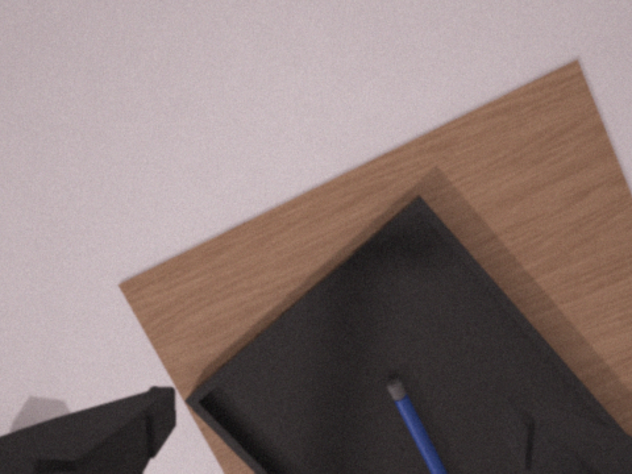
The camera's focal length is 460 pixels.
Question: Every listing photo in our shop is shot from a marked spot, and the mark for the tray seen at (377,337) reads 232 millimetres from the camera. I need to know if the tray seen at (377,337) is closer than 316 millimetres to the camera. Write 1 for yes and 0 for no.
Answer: 1

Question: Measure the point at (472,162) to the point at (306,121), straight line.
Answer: 83 millimetres.

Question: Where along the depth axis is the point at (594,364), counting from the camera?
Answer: 226 millimetres.

